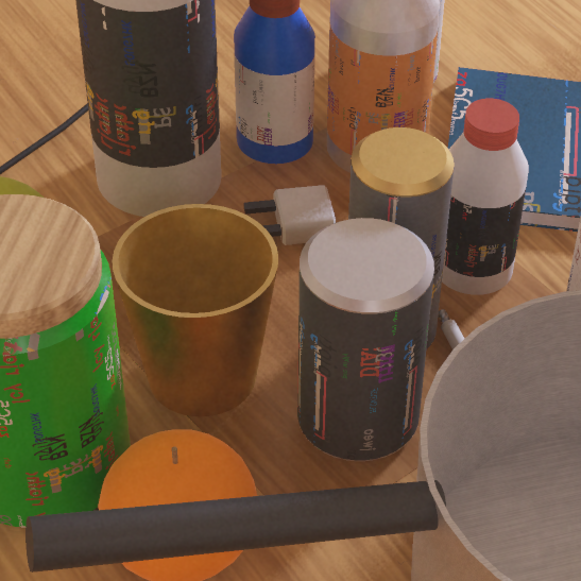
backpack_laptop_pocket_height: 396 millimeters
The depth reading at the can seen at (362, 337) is 728 millimeters.
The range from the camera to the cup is 822 millimeters.
